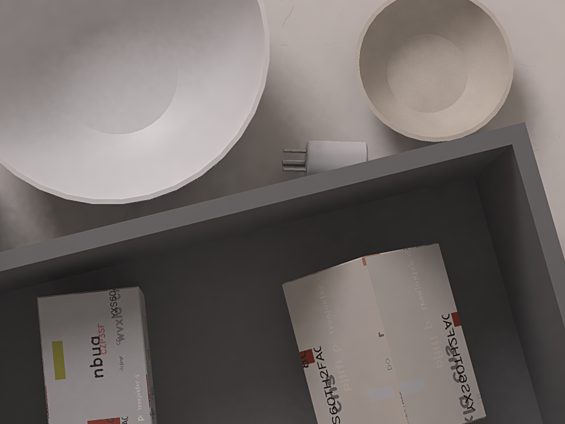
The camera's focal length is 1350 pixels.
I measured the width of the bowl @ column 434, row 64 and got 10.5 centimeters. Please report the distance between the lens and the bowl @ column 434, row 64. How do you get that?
True span: about 10.5 cm, as given
Opposite edges: (378, 8), (489, 120)
Apparent span = sqrt((489 - 378)^2 + (120 - 8)^2) = 158 px
Depth = focal length * true span / apparent span = 1350 * 10.5 / 158 = 89.7 cm
